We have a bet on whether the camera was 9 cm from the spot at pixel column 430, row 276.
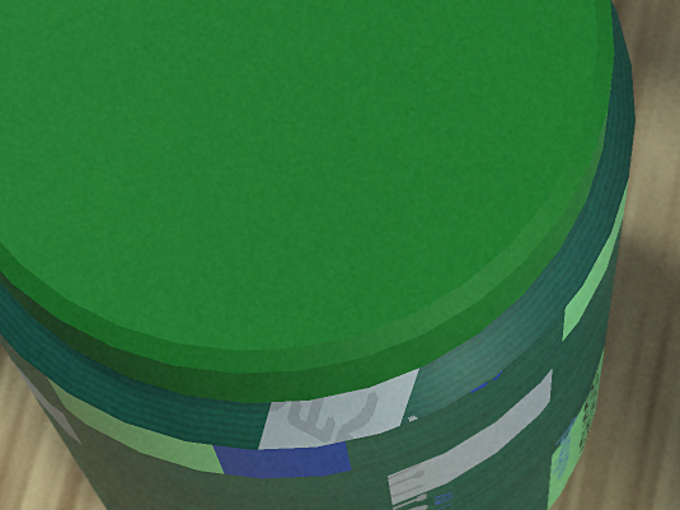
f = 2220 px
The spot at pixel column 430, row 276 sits 24.8 cm from the camera.
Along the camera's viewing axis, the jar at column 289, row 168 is 25.4 cm out.
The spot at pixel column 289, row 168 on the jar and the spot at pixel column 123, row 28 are 2.7 cm apart.
